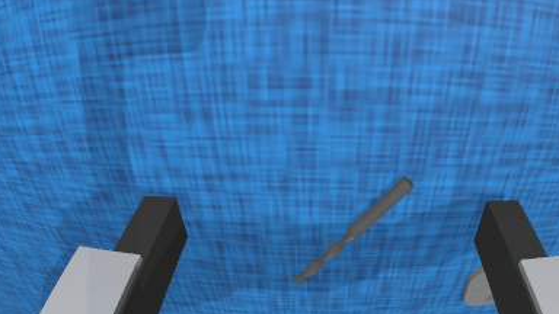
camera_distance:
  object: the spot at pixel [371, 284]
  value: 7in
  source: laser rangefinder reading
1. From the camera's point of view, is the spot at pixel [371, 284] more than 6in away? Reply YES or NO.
YES
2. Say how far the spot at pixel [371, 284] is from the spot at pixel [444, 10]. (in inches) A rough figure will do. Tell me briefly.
5in
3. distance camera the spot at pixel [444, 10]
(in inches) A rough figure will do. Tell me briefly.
Depth: 4in.
